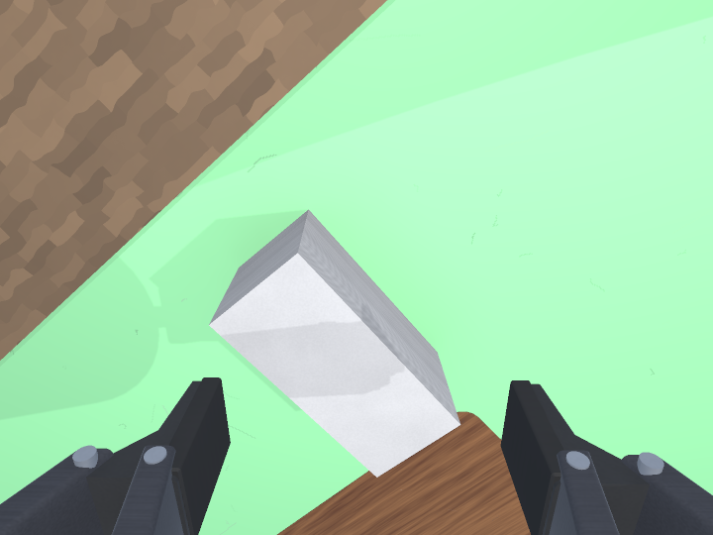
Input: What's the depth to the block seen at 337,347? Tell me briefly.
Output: Depth: 169mm.
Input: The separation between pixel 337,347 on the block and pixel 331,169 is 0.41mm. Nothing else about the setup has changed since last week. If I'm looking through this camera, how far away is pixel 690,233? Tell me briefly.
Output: I'd estimate 210mm.
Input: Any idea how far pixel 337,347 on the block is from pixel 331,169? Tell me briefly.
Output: It looks closer to 73mm, so I'd double-check that 0.41mm.
